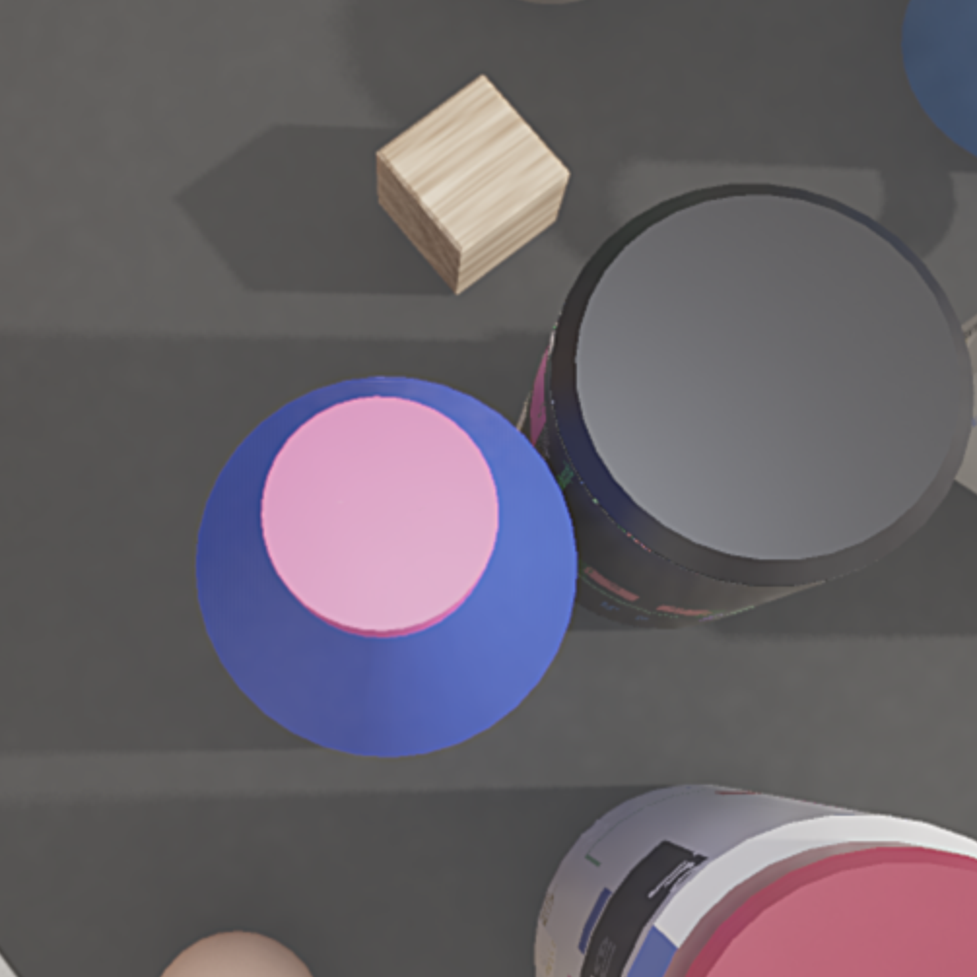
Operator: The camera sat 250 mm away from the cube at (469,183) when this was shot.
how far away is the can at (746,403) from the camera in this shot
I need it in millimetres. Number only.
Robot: 179
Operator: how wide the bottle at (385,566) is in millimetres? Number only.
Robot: 46
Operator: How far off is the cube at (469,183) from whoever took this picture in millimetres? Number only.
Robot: 250
